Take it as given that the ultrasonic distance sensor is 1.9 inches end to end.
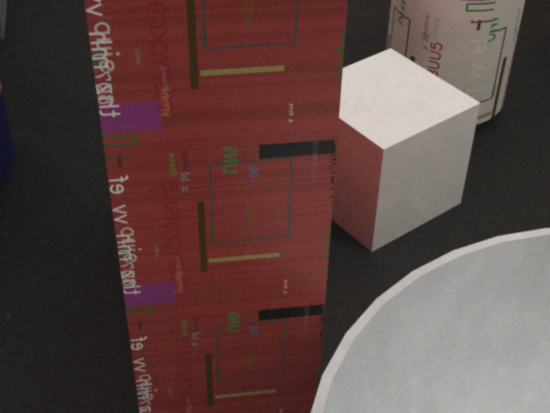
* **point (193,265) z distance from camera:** 9.5 inches.
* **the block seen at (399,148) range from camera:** 14.7 inches.
